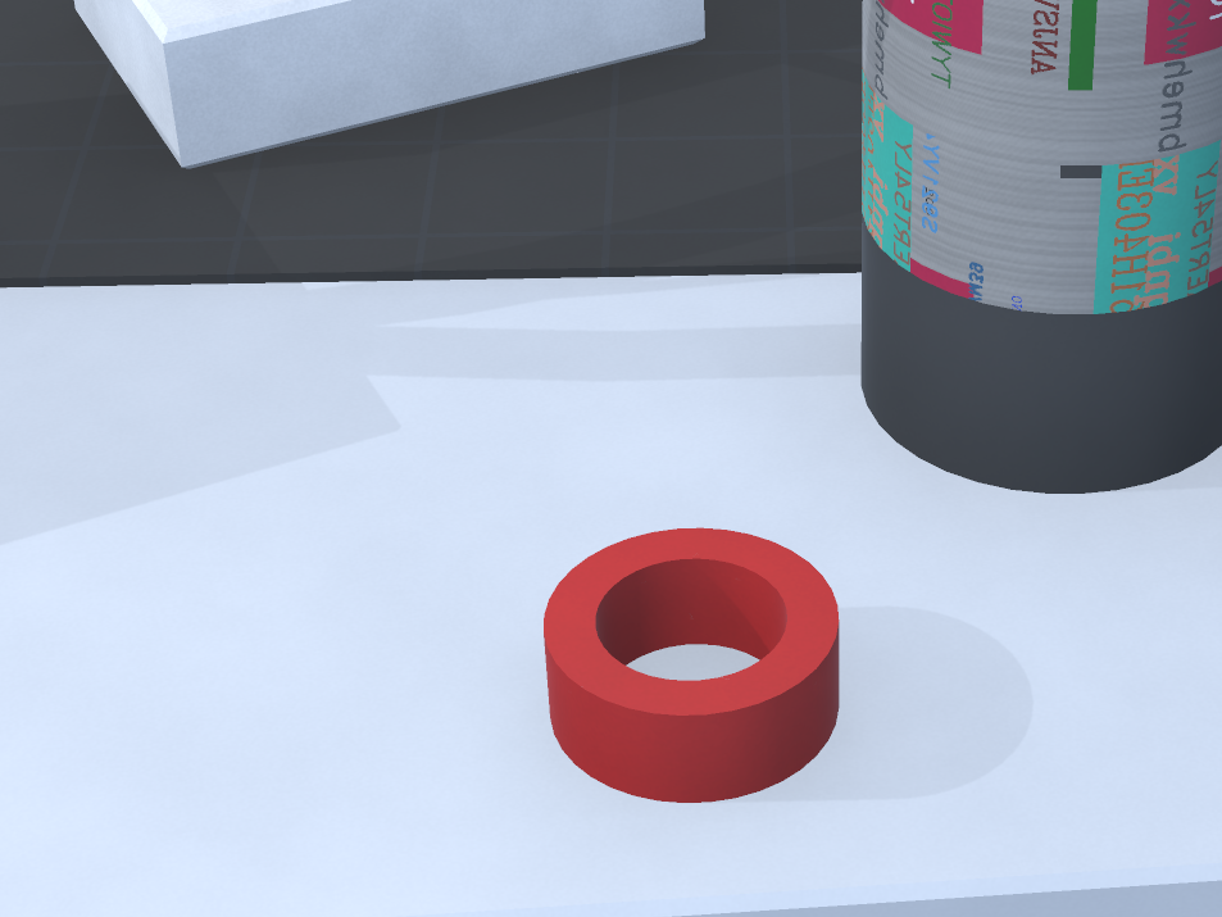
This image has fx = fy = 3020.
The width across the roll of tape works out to 0.048 m.
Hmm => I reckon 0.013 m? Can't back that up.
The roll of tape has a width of 0.048 m.
